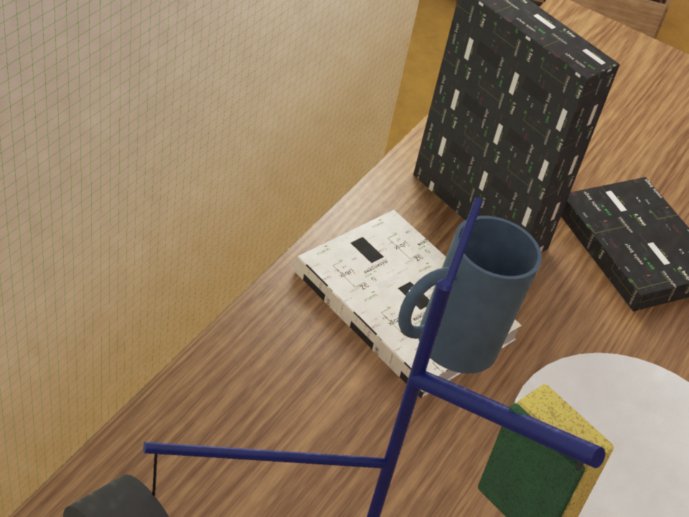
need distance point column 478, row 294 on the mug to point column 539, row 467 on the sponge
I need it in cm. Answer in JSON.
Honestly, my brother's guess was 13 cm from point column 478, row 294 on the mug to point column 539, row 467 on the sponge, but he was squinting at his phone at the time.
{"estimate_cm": 15.2}
